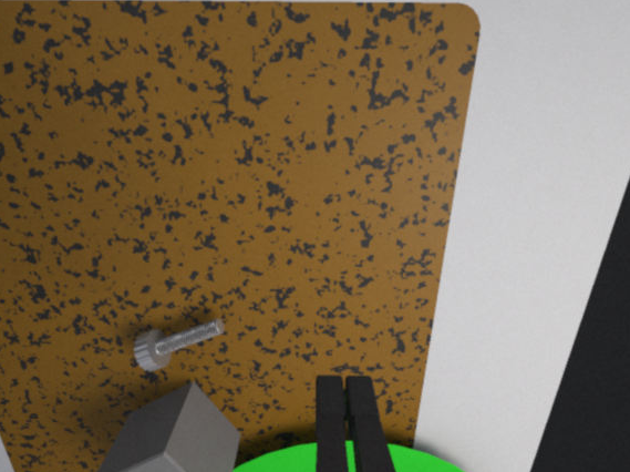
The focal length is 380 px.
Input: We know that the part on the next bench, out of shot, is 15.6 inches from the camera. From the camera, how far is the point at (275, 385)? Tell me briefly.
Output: It's 10 inches away.
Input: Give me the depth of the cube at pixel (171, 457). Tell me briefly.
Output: Maybe 8 inches.
